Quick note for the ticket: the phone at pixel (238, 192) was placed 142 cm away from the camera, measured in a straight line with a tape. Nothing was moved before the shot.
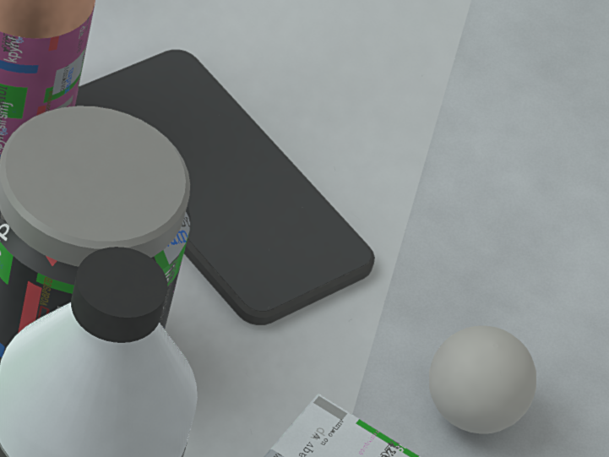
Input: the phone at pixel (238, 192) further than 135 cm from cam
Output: yes
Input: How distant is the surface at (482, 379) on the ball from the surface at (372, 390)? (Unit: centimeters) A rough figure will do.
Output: 6 cm
